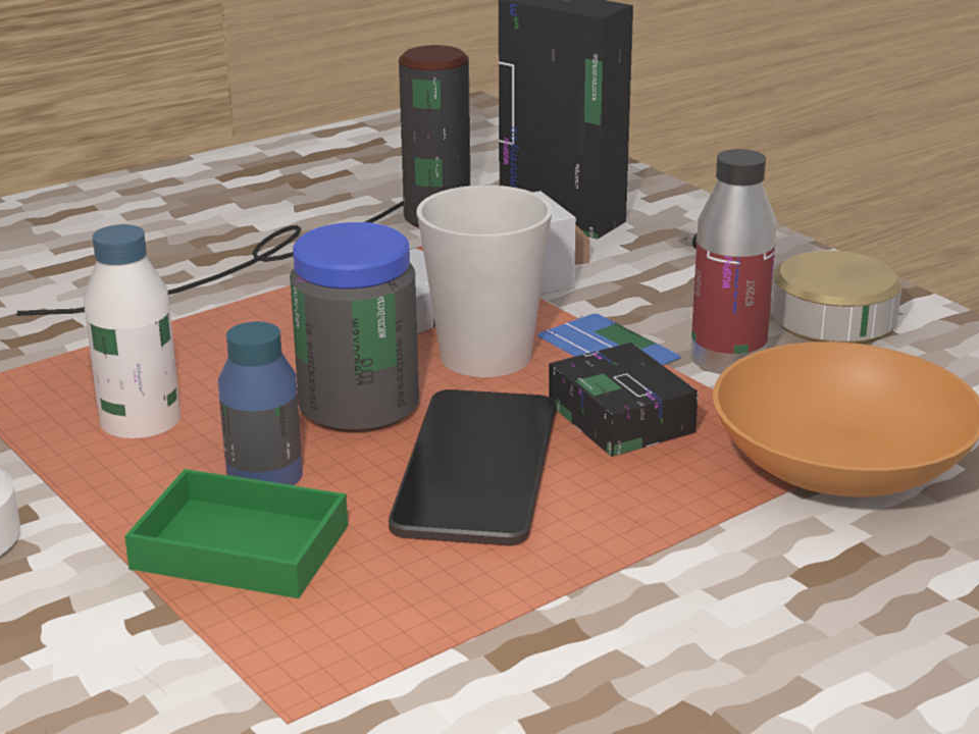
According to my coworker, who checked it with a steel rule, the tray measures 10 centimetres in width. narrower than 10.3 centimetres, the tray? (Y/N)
Y.
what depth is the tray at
85.9 centimetres.
